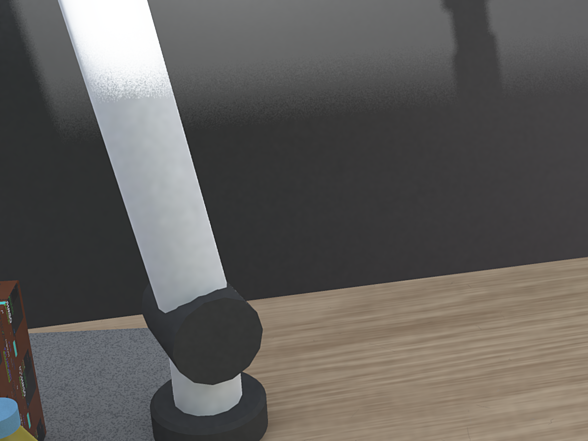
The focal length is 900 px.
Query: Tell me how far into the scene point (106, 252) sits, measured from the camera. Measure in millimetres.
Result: 1352 millimeters
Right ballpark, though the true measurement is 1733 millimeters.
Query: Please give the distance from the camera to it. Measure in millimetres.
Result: 1733 millimeters
